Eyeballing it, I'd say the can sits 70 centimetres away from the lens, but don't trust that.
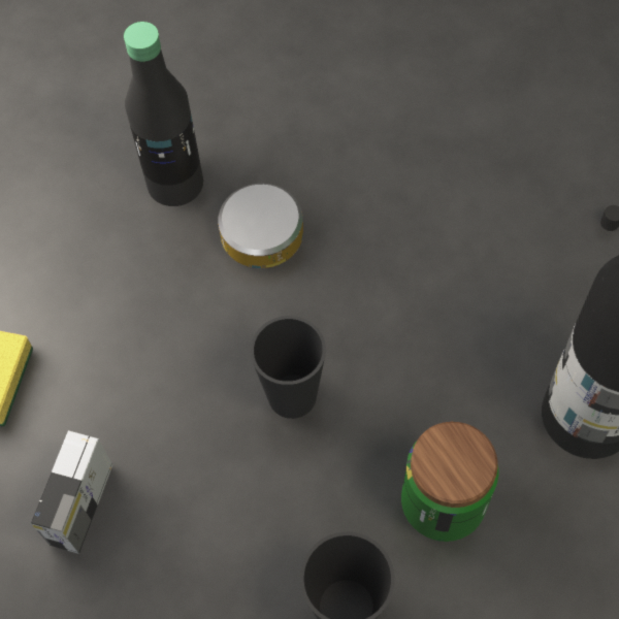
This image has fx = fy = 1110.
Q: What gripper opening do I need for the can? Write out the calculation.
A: Distance from the camera ≈ 111.0 cm
Endpoints: (219, 225), (302, 225)
Size in pixels = 302 − 219 = 83 px
Physical size = distance from the camera × size in pixels ÷ focal length = 111.0 × 83 ÷ 1110 = 8.3 cm
